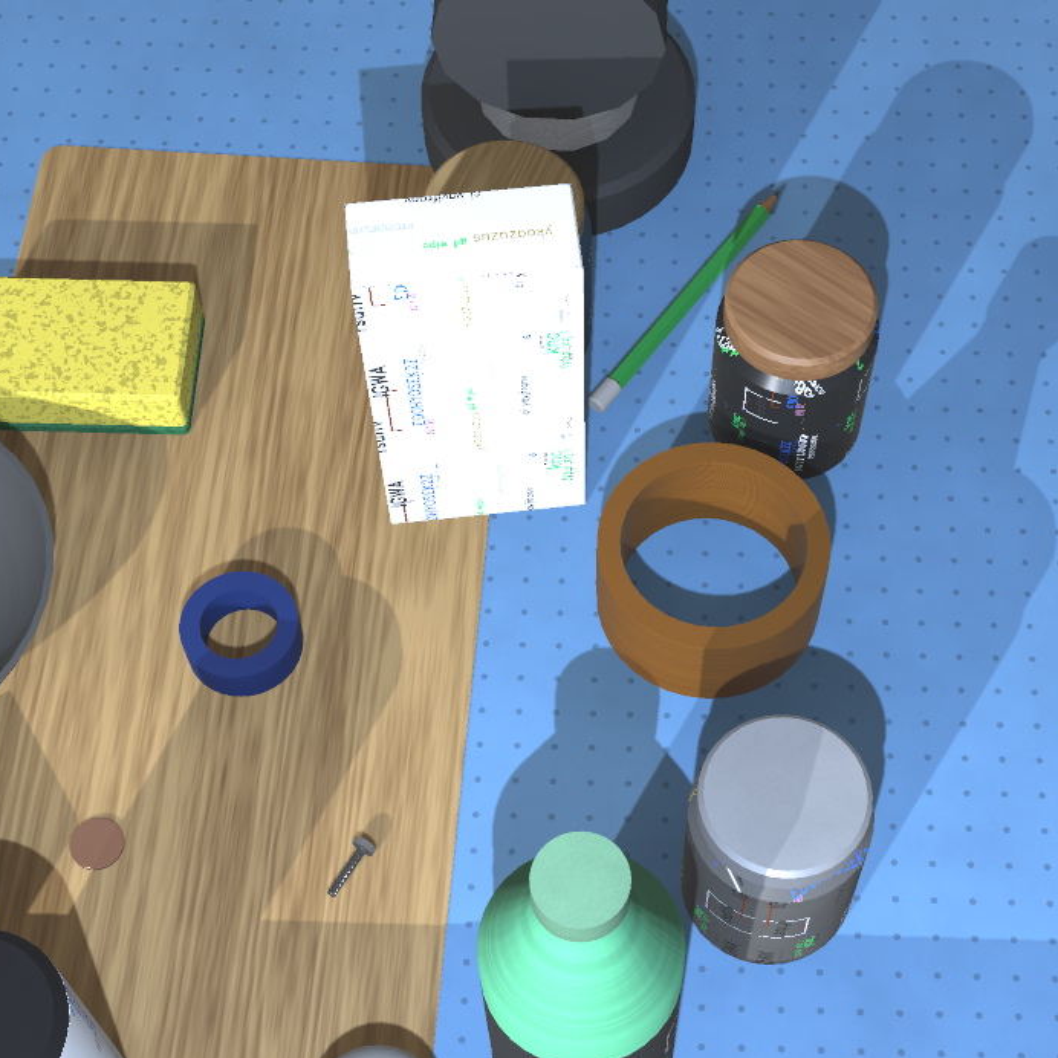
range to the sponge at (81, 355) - 0.919 meters.
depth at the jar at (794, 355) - 0.847 meters.
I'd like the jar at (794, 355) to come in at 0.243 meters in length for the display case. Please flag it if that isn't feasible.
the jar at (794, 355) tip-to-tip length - 0.093 meters.
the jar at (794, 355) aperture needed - 0.065 meters.
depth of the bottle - 0.645 meters.
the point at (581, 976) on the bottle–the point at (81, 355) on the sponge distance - 0.412 meters.
